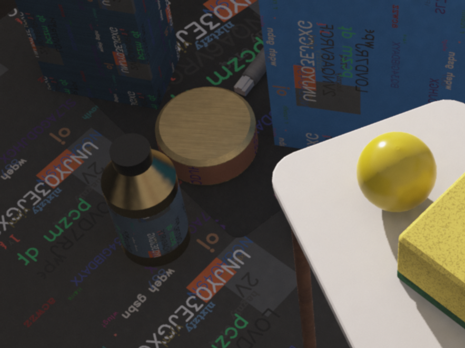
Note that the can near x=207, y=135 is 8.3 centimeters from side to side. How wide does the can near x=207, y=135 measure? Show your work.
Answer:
Real size ≈ 8.3 cm (given)
So the width is 8.3 cm.
